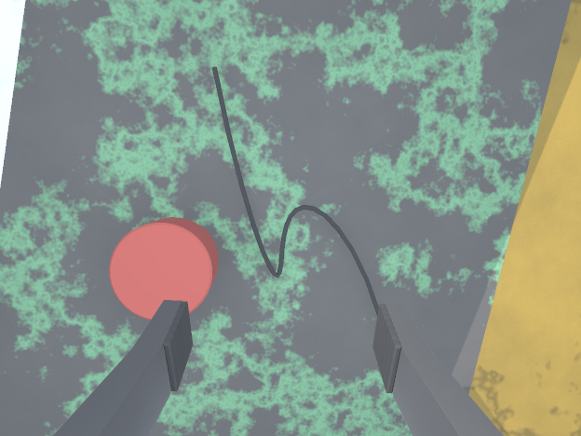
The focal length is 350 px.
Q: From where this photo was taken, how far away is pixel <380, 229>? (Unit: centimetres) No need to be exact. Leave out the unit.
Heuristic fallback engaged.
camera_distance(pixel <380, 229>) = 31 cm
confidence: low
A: 23
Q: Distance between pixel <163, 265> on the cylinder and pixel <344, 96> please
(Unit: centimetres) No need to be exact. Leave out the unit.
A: 15
